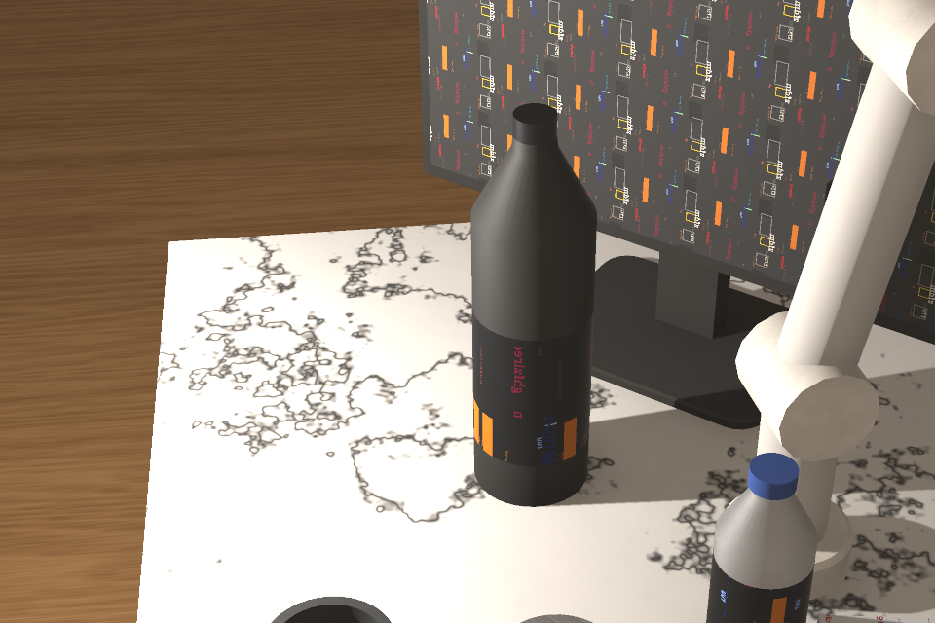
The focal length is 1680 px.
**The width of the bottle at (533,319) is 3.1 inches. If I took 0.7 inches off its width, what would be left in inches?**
2.4

